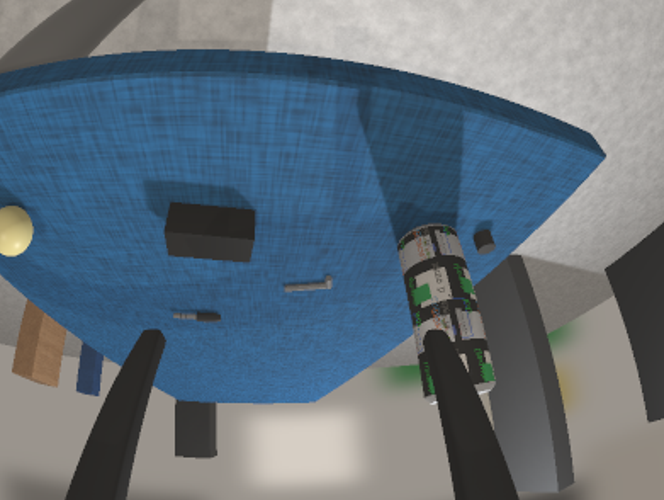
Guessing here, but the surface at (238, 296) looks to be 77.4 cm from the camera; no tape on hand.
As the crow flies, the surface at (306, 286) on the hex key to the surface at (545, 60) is 115.5 cm.
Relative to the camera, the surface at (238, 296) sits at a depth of 35.2 cm.
